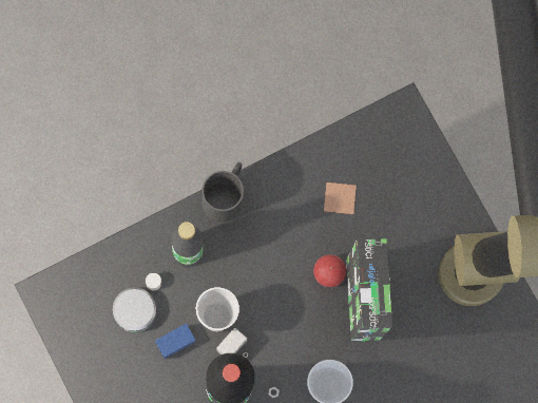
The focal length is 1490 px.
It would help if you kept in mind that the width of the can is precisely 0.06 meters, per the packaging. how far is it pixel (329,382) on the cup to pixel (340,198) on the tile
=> 0.27 meters
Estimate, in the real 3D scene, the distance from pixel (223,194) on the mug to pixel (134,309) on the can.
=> 0.22 meters
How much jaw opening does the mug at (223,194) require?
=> 0.06 meters
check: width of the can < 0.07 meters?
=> yes
